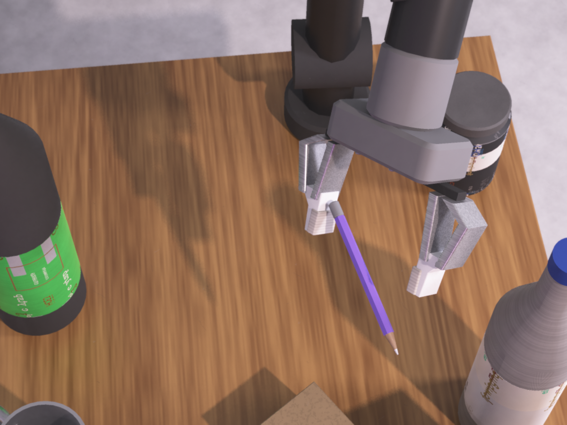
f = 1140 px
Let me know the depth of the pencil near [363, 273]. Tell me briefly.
The pencil near [363, 273] has a depth from the camera of 33.7 in.
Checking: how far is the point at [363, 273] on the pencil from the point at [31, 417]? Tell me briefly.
The point at [363, 273] on the pencil and the point at [31, 417] are 12.2 in apart.
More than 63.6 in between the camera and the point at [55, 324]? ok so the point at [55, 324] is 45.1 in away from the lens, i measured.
no
